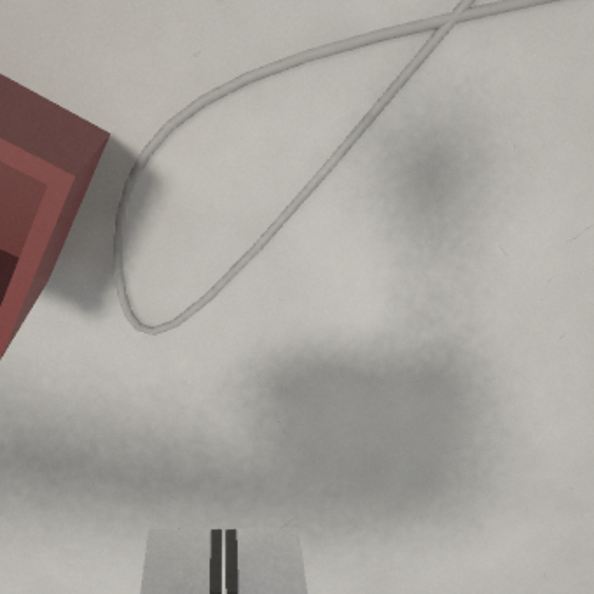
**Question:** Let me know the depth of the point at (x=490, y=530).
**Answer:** around 34.6 cm

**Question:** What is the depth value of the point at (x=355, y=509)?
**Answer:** around 32.6 cm

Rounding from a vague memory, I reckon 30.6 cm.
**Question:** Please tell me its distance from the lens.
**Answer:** around 32.6 cm

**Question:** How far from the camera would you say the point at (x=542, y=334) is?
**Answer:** around 29.2 cm

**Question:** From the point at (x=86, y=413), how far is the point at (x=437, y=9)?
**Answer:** around 22.6 cm

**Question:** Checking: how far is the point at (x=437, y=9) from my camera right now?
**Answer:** around 22.7 cm

